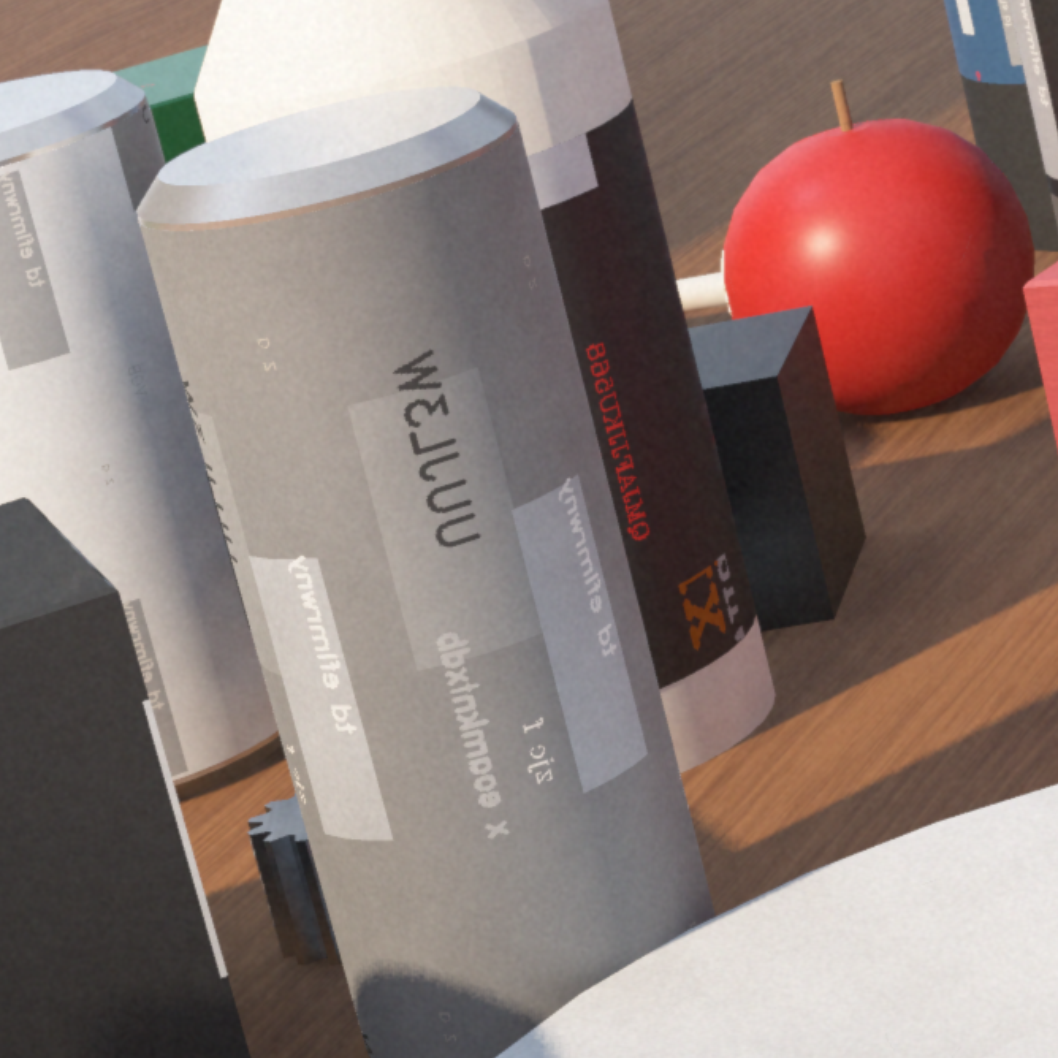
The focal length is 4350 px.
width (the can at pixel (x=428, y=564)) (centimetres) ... 5.2
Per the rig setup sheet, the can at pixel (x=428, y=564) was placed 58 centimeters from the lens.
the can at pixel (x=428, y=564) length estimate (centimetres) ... 12.9
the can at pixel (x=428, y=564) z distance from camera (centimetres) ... 58
